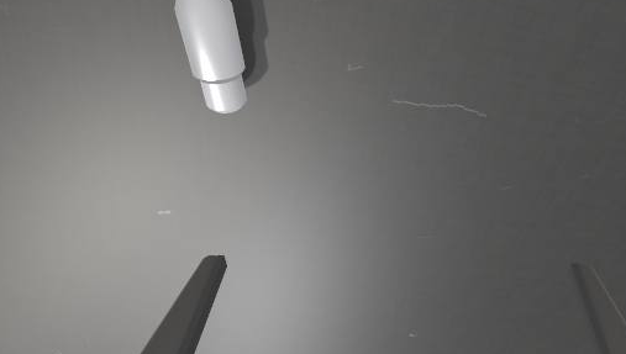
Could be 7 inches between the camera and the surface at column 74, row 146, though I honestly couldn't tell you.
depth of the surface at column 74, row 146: 9 inches
